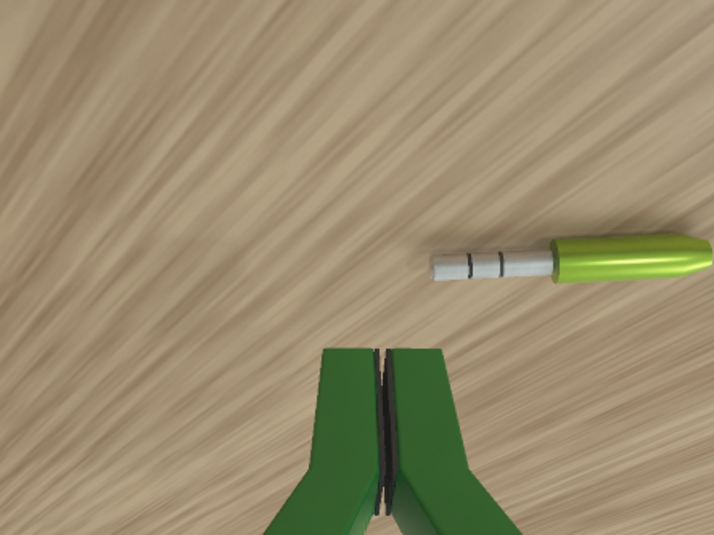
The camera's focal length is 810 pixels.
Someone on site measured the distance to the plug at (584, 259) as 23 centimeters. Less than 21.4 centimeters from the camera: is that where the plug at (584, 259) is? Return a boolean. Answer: False
